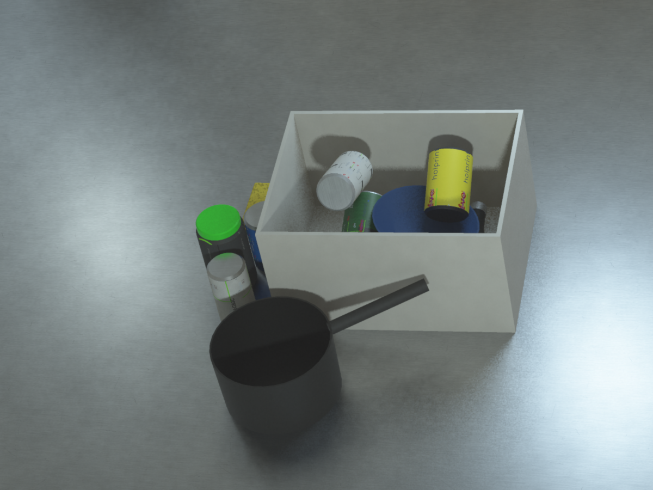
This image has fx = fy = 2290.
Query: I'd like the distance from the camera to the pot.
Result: 3.78 metres
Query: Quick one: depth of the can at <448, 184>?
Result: 3.77 metres
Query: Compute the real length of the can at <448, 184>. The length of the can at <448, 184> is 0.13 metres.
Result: 0.13 metres
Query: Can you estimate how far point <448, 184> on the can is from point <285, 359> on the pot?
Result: 0.41 metres
